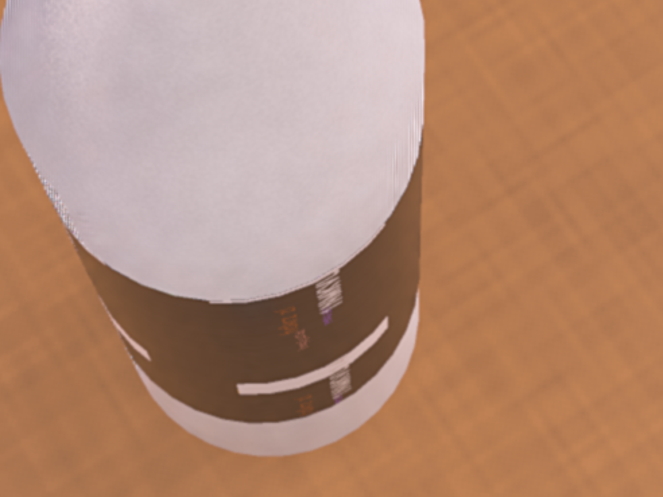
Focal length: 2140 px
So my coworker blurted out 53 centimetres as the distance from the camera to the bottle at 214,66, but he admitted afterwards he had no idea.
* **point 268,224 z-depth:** 36.8 centimetres
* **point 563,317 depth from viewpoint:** 55.6 centimetres
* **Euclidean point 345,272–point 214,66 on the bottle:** 8.6 centimetres
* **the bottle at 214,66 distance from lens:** 33.7 centimetres
